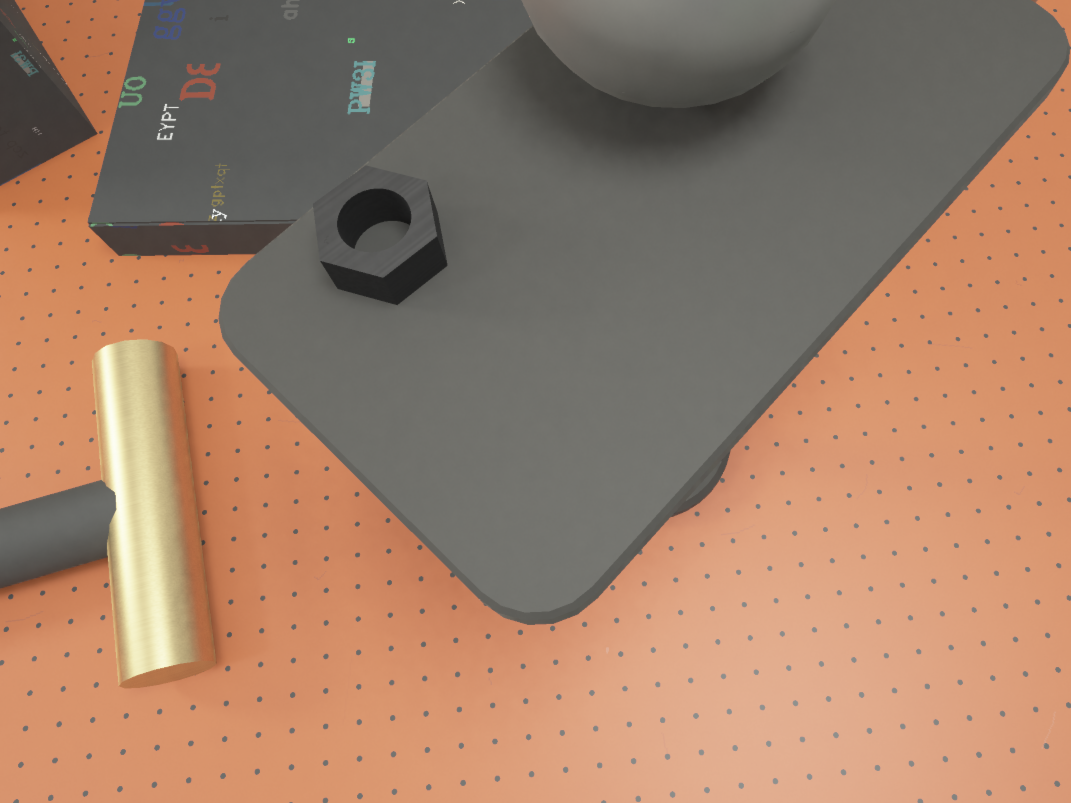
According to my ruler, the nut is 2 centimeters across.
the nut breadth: 2 centimeters
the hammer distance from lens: 26 centimeters
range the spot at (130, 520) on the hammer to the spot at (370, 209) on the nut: 17 centimeters
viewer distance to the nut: 15 centimeters
